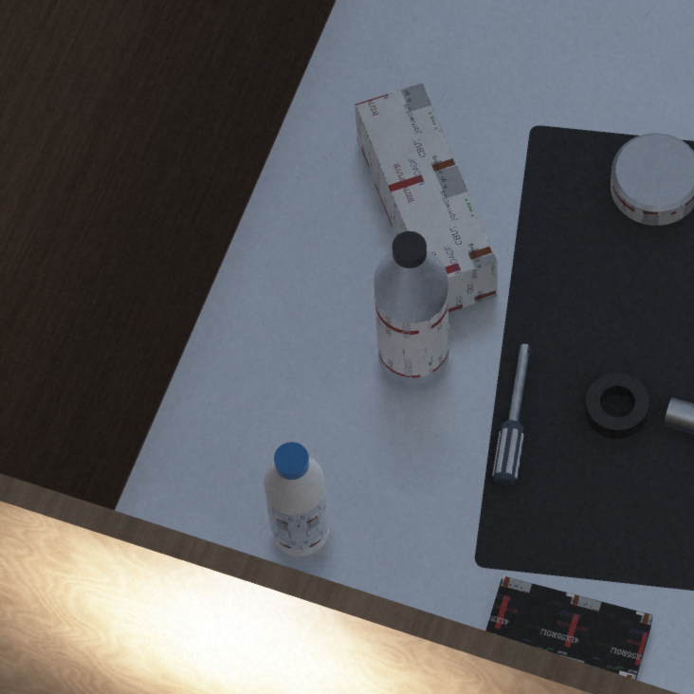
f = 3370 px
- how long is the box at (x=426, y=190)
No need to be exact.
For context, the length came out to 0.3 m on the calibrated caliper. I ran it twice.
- 0.3 m.
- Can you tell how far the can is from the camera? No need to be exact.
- 4.4 m.
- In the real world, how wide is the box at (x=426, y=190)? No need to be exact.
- 0.1 m.
